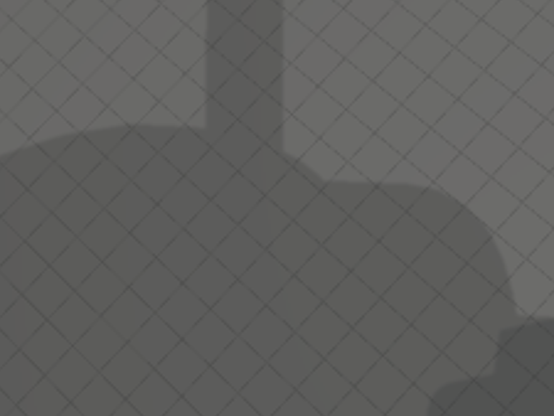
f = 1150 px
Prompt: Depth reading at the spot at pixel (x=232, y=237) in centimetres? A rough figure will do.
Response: 31

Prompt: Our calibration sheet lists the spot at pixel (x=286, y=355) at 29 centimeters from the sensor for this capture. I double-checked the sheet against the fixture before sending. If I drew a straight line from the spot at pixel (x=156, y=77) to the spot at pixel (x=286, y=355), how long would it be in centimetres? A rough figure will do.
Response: 9

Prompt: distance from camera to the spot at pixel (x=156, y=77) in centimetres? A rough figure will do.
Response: 32

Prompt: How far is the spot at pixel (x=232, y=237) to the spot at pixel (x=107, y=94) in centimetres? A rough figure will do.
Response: 6

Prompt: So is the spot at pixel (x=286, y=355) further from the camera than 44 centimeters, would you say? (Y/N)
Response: N

